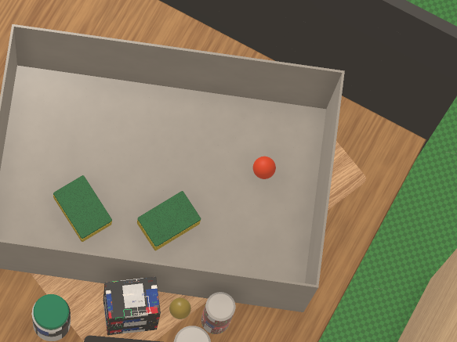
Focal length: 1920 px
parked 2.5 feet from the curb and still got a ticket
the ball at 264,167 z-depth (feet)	11.7
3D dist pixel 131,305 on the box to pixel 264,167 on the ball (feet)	1.3
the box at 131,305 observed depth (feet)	11.1
